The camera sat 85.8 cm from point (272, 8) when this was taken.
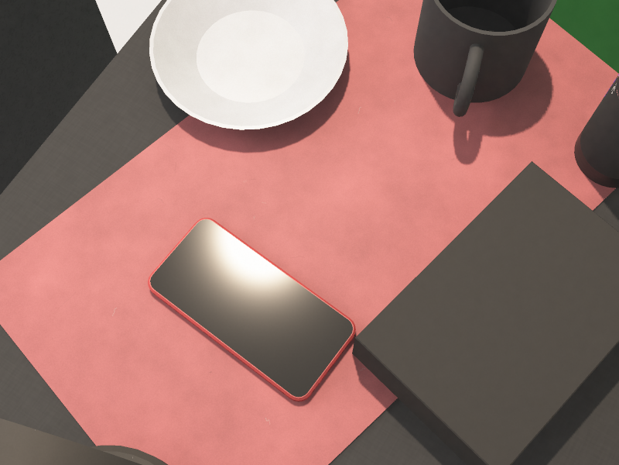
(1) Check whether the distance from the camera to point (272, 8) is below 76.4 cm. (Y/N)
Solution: N
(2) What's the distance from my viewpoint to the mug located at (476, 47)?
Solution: It's 72.5 cm away.
